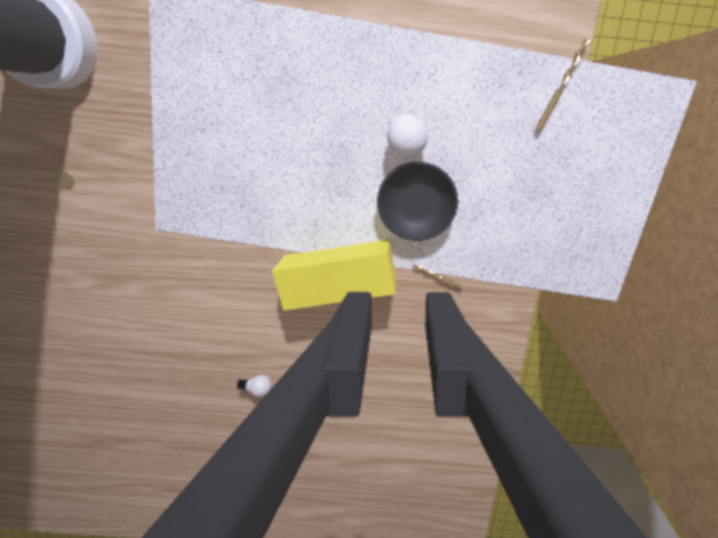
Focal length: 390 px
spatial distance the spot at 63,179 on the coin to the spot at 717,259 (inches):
35.7
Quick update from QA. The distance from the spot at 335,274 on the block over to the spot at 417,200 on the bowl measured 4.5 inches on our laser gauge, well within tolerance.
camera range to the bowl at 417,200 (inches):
15.8
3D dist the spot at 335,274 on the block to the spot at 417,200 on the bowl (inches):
4.5
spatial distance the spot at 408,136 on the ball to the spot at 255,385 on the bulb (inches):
13.5
